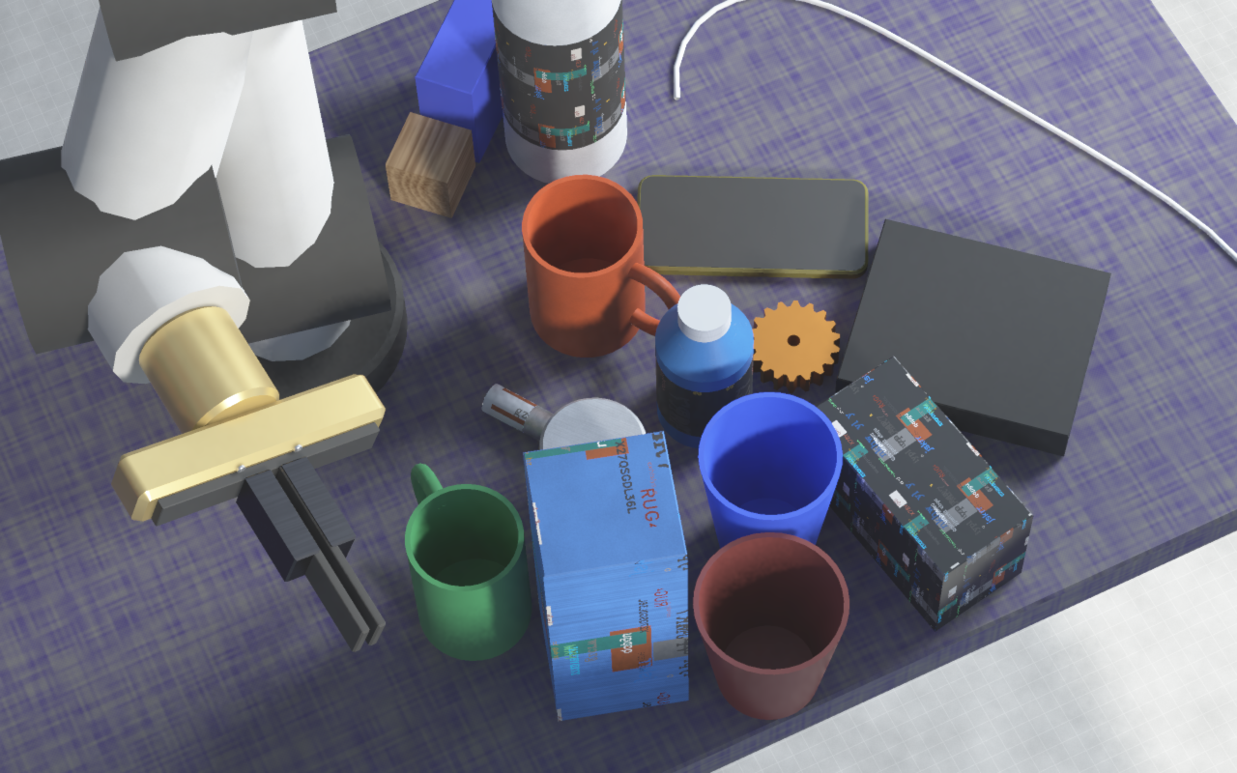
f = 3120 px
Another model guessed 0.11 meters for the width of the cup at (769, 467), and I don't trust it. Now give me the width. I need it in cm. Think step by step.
Distance ≈ 172.9 cm
Opposite edges: (701, 472), (841, 466)
Size in pixels = √((841 − 701)² + (472 − 466)²) = 140 px
Physical size = distance × size in pixels ÷ focal length = 172.9 × 140 ÷ 3120 = 7.8 cm
